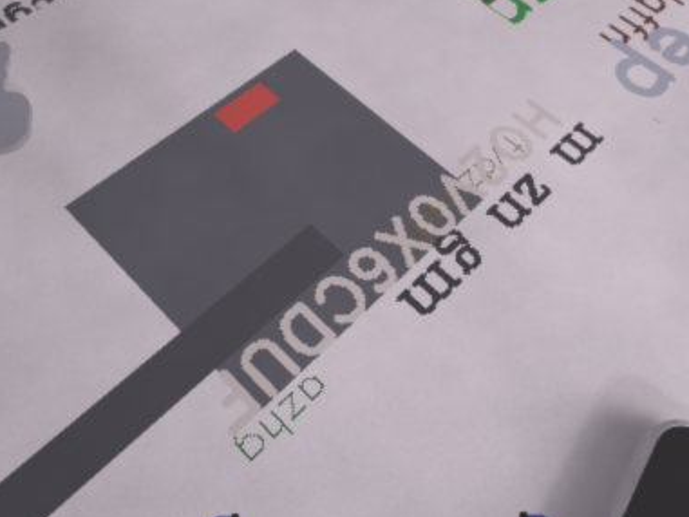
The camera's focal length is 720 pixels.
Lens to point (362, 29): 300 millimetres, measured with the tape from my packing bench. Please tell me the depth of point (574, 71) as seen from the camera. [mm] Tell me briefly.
That's 293 millimetres.

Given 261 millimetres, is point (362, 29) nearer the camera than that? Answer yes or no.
no

